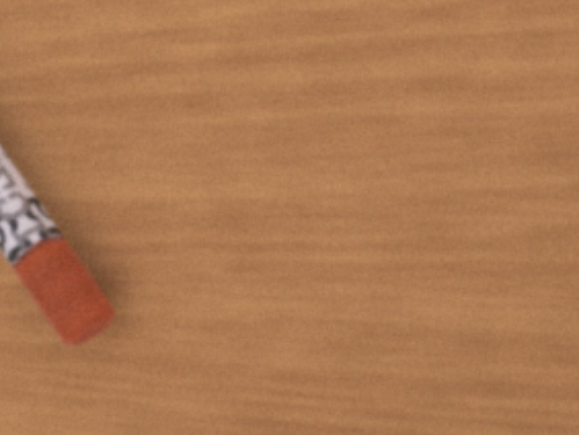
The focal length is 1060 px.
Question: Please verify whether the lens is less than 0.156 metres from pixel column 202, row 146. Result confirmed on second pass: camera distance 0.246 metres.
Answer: Nope

